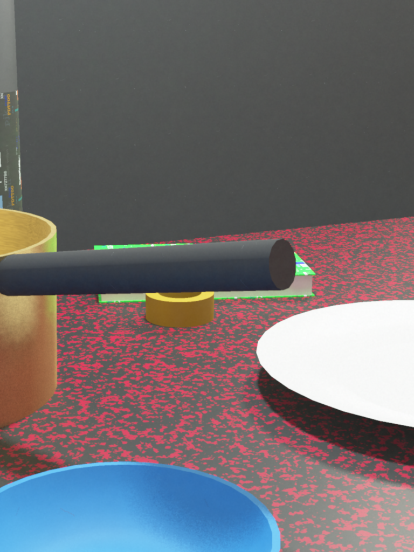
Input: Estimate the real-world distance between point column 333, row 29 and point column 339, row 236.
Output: approx. 0.368 m
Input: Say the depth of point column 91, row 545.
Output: approx. 0.412 m
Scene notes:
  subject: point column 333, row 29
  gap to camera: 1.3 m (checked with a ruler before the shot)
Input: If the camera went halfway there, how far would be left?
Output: 0.65 m
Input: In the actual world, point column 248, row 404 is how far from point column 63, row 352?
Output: approx. 0.153 m
